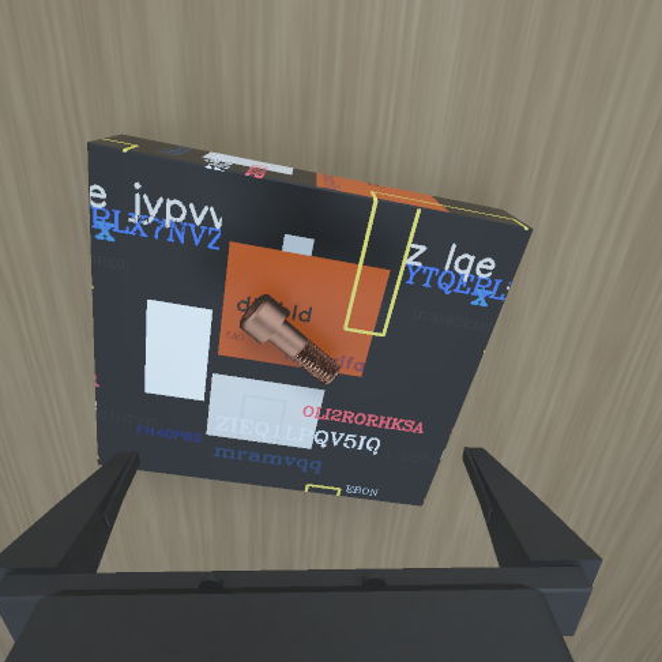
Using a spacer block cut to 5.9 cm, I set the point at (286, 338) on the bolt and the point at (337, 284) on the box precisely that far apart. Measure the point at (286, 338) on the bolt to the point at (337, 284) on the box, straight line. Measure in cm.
5.9 cm
